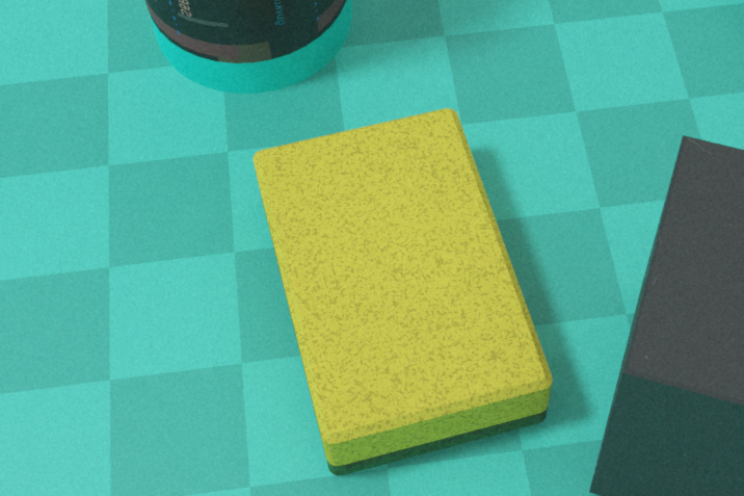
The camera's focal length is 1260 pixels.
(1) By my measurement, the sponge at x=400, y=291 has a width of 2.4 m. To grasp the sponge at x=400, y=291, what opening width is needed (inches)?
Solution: Roughly 2.4 inches. The 2.4 m figure must have the wrong number or unit.
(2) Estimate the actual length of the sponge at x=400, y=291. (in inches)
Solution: I'd say 3.7 inches.
